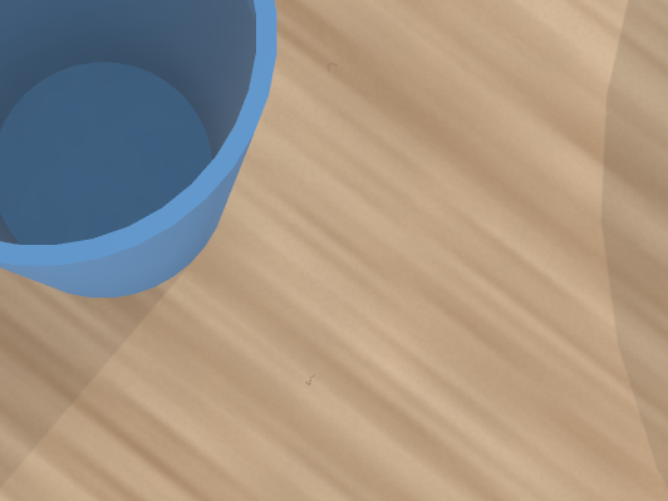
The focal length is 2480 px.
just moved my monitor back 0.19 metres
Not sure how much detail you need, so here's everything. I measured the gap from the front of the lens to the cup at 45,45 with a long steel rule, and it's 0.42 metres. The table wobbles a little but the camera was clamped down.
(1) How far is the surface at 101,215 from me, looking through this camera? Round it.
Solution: 0.43 metres
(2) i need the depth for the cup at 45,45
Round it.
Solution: 0.42 metres
